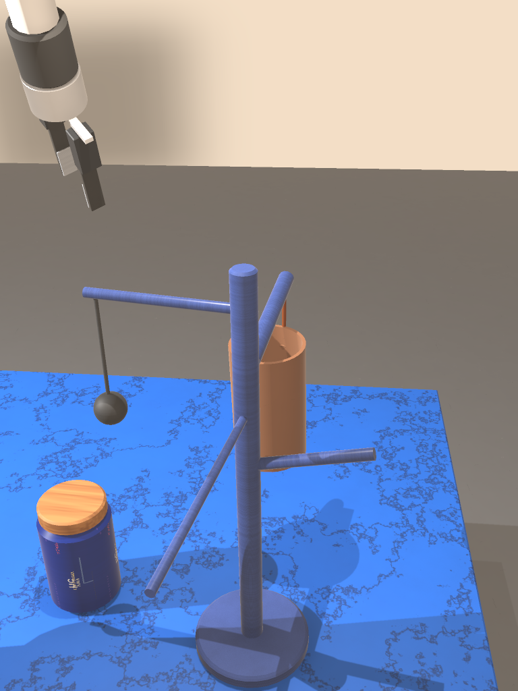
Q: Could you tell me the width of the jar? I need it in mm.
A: ~65 mm
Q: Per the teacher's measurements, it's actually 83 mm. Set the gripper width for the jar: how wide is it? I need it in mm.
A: 83 mm
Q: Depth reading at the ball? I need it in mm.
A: ~719 mm
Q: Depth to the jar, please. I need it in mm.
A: ~825 mm
